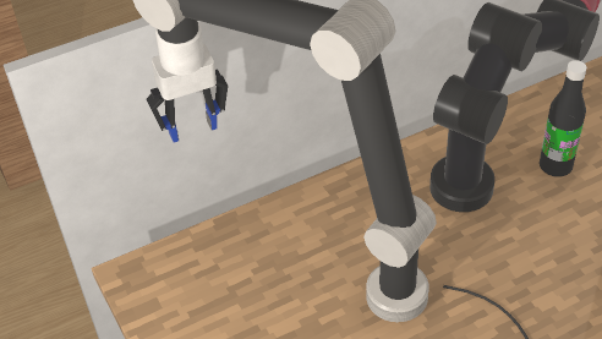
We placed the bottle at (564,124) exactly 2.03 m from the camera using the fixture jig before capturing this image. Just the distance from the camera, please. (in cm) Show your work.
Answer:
Depth ~ 203.0 cm (given)
No estimate is needed, so the answer is 203.0 cm.
